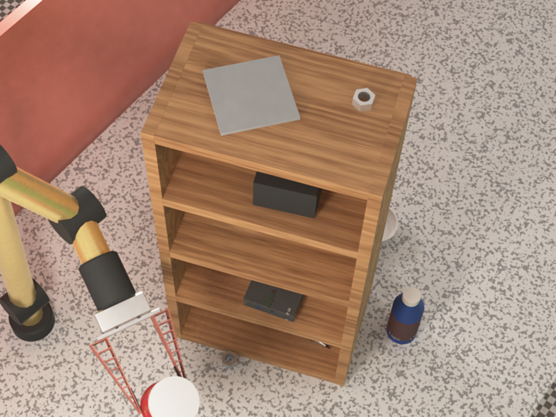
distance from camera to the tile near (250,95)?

137 cm

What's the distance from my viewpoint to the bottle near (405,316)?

180 cm

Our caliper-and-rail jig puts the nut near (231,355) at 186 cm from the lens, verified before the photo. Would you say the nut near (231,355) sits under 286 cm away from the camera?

yep

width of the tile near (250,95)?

10 cm

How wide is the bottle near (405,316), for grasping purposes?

5 cm

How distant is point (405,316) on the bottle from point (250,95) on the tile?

59 cm

